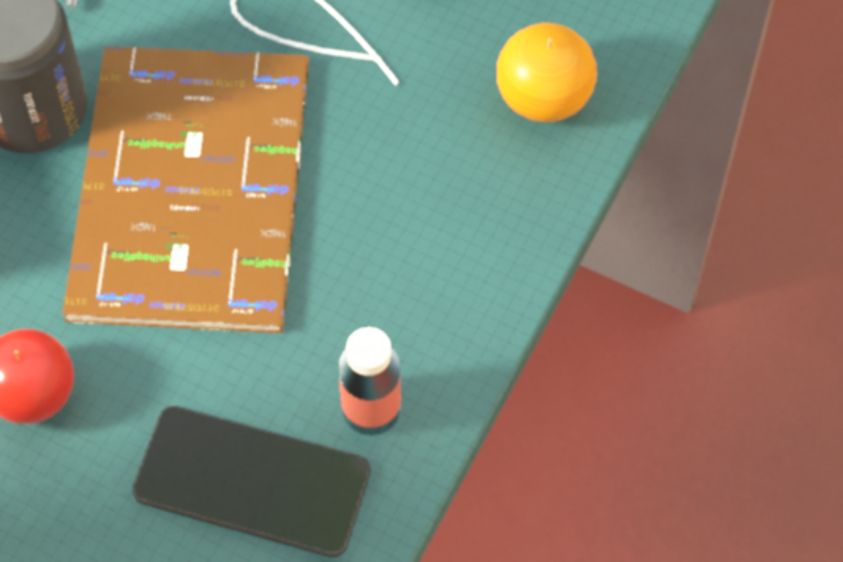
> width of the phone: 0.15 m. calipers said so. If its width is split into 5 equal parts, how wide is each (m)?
0.03 m
